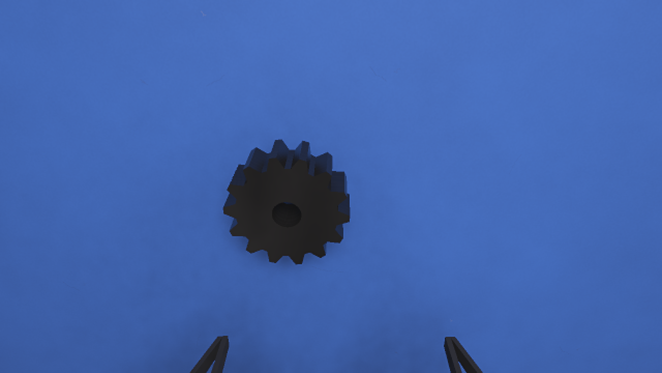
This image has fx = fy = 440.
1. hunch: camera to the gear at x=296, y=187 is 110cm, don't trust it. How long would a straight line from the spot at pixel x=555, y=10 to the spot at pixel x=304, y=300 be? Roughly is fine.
~16cm
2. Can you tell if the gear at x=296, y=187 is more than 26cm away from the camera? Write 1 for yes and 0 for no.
0
